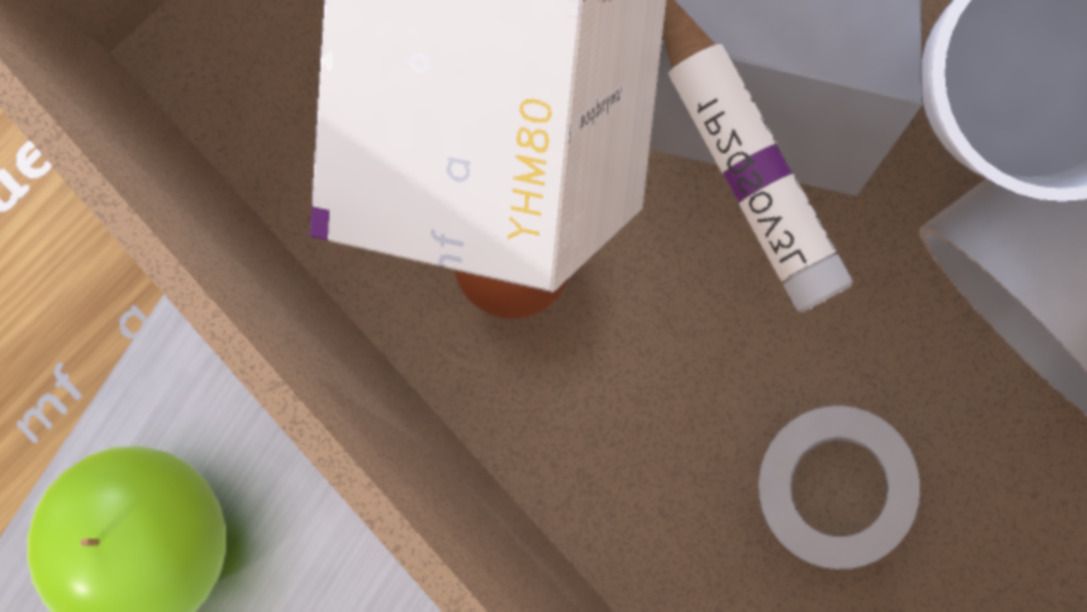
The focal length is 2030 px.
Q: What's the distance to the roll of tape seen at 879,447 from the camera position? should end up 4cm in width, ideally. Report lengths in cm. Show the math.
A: Real size ≈ 5.1 cm
Opposite edges: (759, 488), (918, 488)
Apparent size = 918 - 759 = 159 px
Distance from the camera = focal length * real size / apparent size = 2030 * 5.1 / 159 = 65.1 cm
